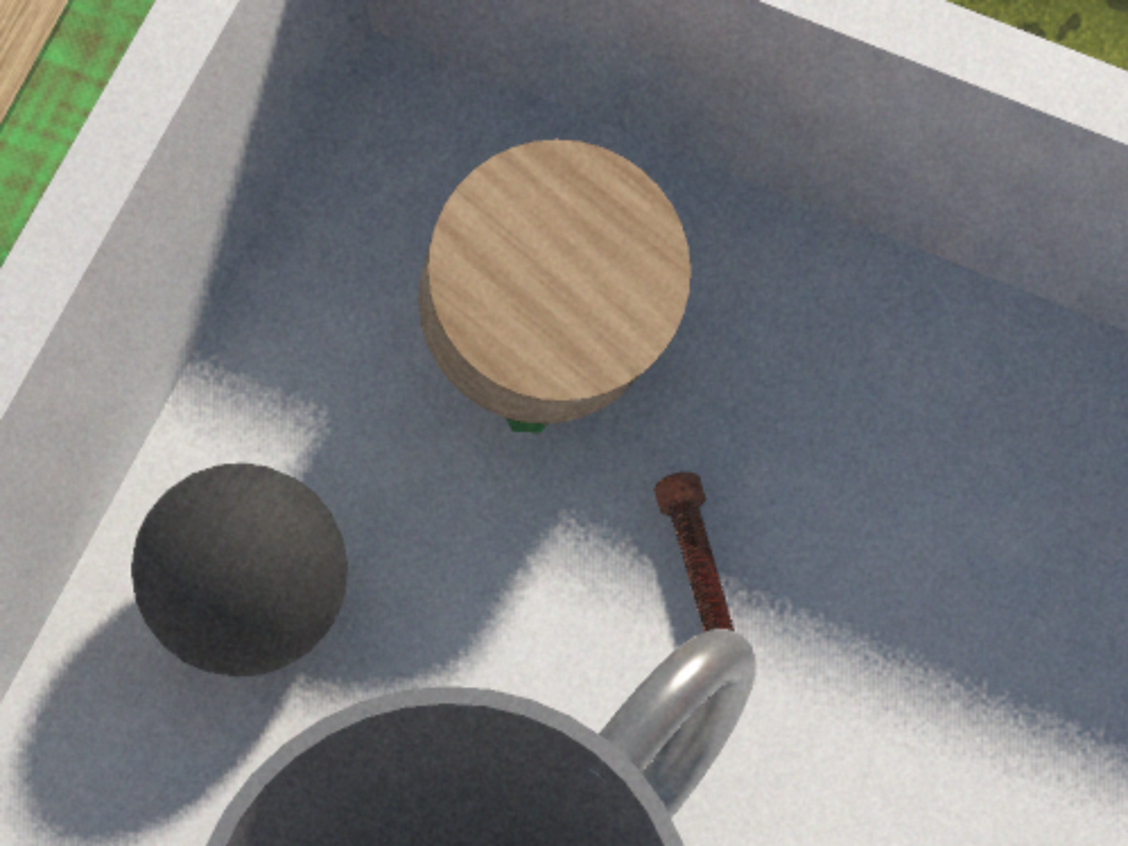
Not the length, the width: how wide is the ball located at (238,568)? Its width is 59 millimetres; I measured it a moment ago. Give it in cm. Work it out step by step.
True size ≈ 5.9 cm (your figure)
Answer: 5.9 cm
